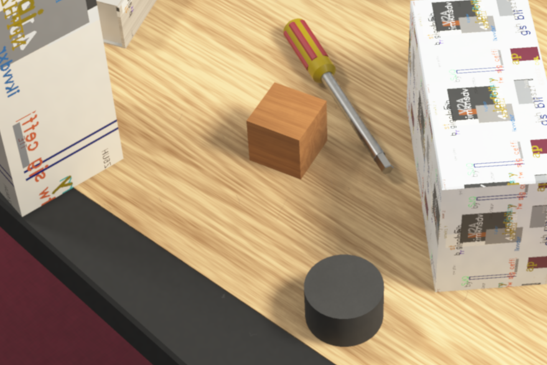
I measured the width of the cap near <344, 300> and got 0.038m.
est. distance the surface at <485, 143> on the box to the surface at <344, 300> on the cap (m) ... 0.101
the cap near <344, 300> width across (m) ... 0.038
